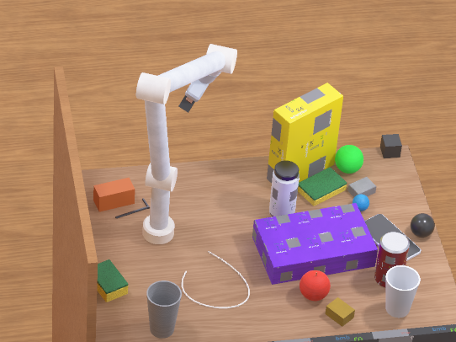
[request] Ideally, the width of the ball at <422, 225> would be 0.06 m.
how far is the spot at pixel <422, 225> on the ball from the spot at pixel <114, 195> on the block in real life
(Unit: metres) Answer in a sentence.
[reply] From the spot at pixel <114, 195> on the block to the spot at pixel <422, 225> on the ball it is 0.71 m.
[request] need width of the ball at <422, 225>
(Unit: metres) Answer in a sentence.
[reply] The ball at <422, 225> has a width of 0.05 m.
